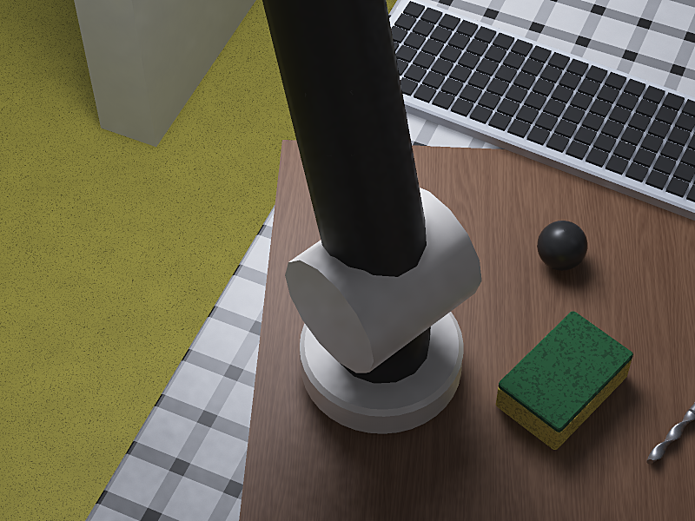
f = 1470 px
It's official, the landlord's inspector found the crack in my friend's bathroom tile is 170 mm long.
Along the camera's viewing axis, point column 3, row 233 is 2354 mm out.
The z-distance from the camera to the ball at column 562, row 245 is 1234 mm.
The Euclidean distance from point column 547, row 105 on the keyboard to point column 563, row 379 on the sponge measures 308 mm.
